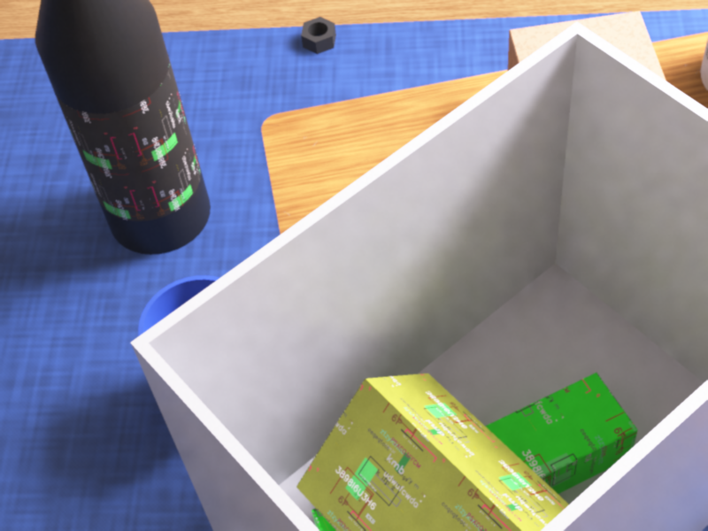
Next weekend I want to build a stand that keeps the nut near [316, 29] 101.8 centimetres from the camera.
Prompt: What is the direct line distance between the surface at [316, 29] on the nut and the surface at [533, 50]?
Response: Roughly 20.3 centimetres.

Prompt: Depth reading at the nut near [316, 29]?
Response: That's 98.4 centimetres.

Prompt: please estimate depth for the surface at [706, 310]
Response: The surface at [706, 310] sits about 72 centimetres away.

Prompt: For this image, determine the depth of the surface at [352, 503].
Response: It's roughly 67.8 centimetres from the lens.

